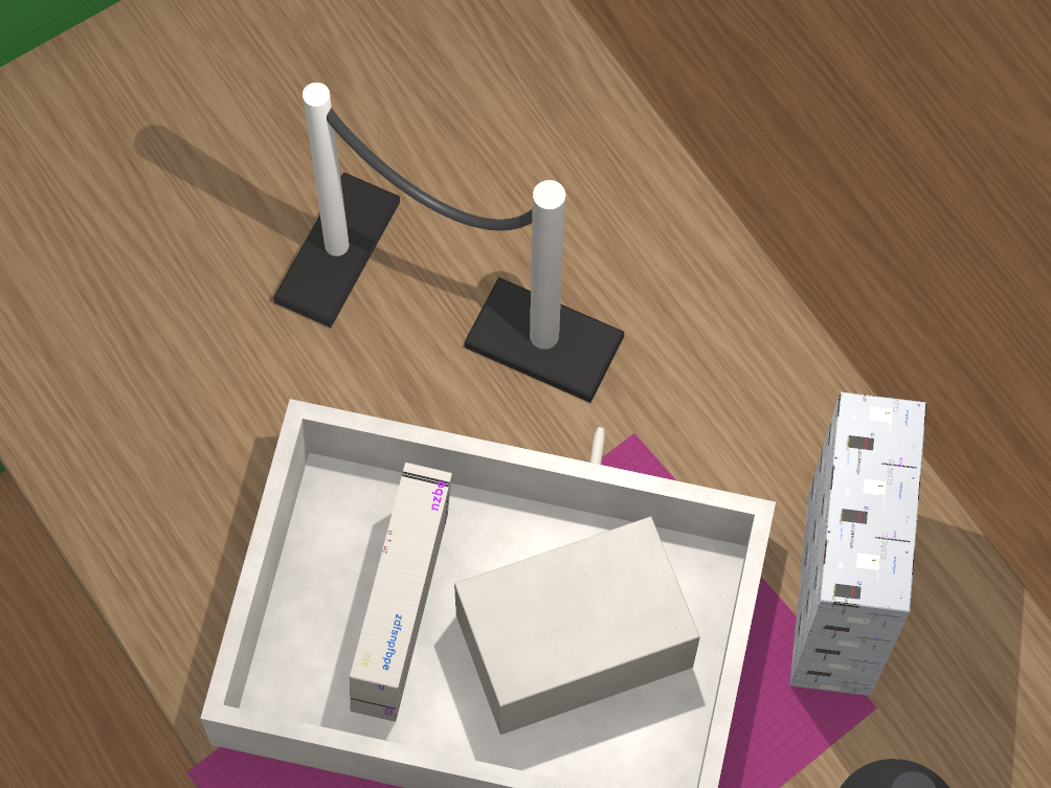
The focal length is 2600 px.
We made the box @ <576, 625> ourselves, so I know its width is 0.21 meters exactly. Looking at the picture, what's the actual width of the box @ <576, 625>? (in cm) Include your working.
Physical size = 21.0 cm (your figure)
No estimate is needed, so the answer is 21.0 cm.
